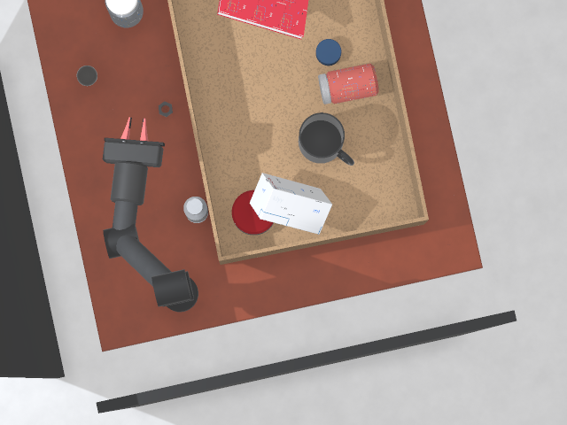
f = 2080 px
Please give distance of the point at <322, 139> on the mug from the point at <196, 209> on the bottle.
Around 0.3 m
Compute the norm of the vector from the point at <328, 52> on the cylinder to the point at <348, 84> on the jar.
Around 0.09 m
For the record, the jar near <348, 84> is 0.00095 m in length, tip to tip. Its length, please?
Roughly 0.11 m. The 0.00095 m figure must have the wrong number or unit.
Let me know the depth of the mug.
Around 4.02 m
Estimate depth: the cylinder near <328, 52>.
Around 4.01 m
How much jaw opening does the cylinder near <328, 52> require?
Around 0.05 m
